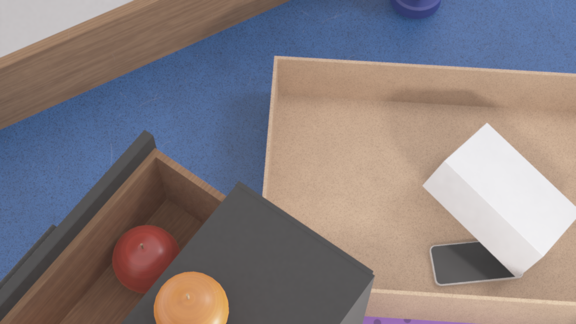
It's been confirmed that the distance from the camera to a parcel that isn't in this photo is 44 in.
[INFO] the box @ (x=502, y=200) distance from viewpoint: 58.2 in
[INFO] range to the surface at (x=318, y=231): 62.4 in
